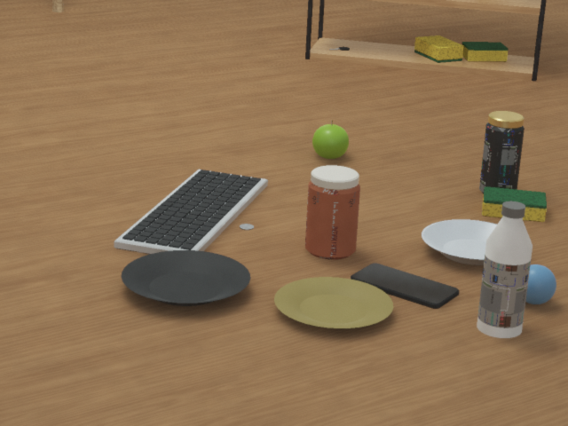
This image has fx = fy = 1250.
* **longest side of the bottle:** 0.19 meters
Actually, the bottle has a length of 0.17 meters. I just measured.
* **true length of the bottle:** 0.17 meters
